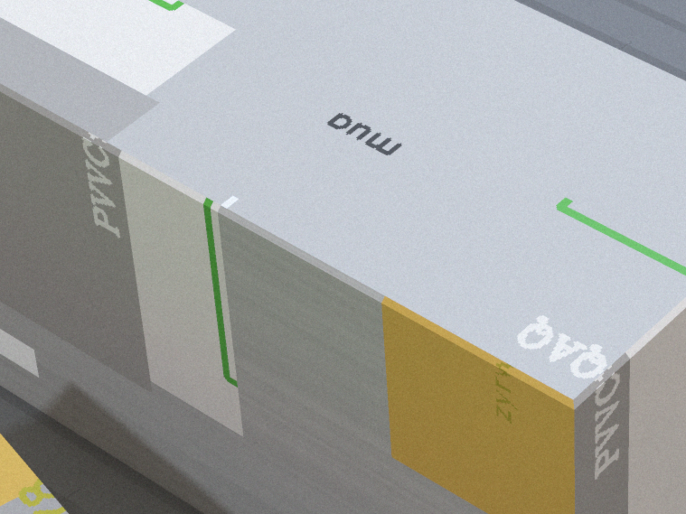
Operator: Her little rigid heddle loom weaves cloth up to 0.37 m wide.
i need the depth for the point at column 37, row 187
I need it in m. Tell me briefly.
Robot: Looks like 0.463 m.
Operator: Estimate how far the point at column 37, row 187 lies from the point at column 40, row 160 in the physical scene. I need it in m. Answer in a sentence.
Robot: It comes to 0.007 m.
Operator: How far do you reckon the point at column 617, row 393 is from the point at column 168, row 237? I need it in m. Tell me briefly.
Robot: Roughly 0.078 m in a straight line.
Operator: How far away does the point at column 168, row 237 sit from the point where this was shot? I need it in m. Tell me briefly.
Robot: Roughly 0.445 m.
